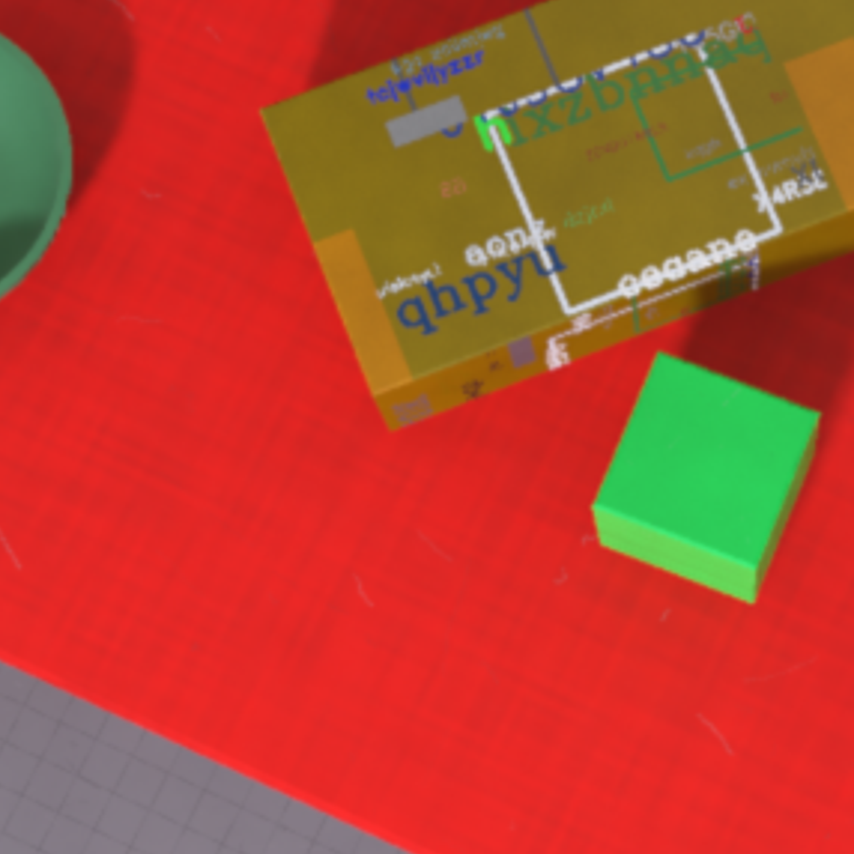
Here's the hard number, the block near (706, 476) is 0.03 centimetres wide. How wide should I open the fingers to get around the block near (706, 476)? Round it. I think there's been a mix-up: it looks like 5 centimetres, not 0.03 centimetres.
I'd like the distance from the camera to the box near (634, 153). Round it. 67 centimetres
